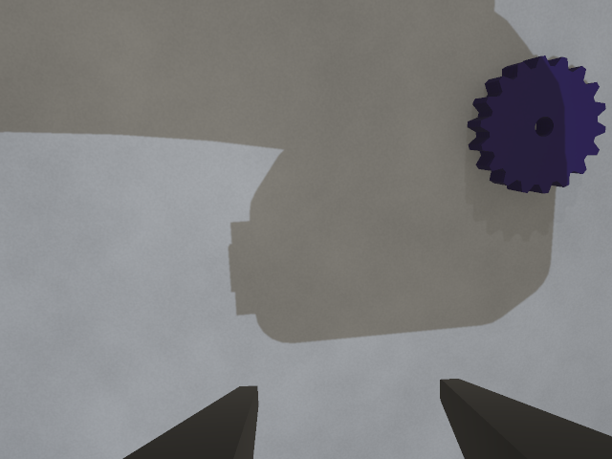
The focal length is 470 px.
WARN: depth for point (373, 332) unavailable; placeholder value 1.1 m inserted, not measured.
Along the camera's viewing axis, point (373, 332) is 0.163 m out.
